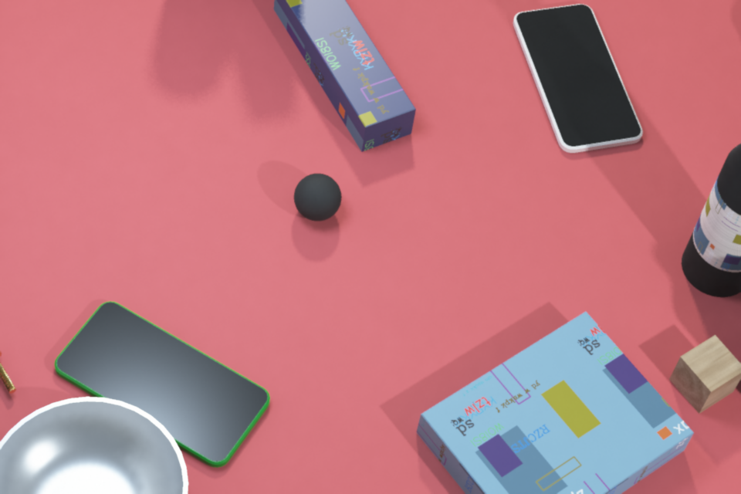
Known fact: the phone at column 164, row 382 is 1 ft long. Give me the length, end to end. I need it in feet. 1 ft.
